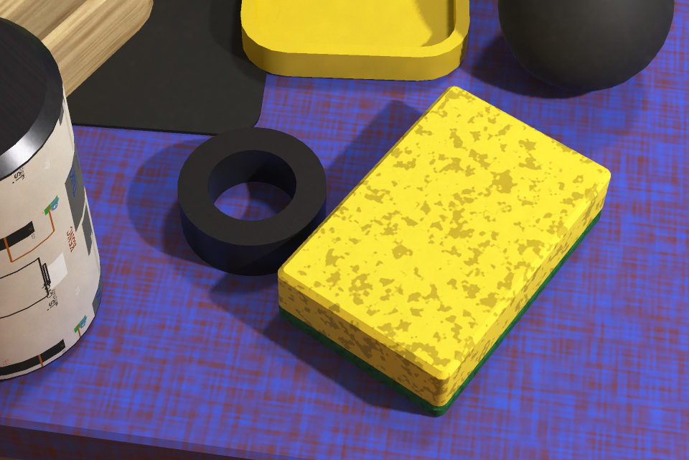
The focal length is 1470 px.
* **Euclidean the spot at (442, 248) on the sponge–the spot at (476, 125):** 0.057 m
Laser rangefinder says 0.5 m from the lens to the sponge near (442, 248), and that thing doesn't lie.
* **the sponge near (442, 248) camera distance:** 0.5 m
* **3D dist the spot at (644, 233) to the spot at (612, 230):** 0.012 m
